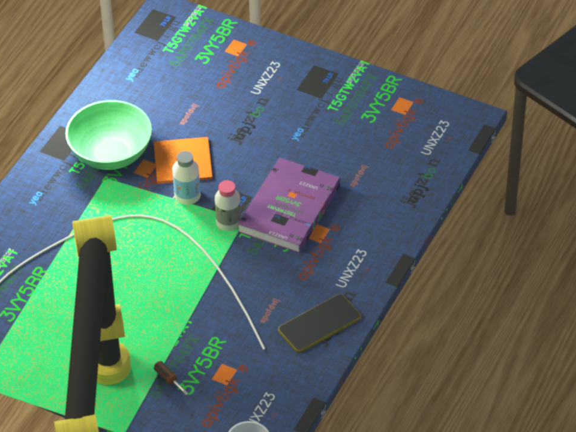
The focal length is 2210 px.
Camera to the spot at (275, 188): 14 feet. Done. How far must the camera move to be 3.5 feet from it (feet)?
That comes to 10.5 feet.
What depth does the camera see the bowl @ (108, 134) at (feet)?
The bowl @ (108, 134) is at a depth of 14.4 feet.
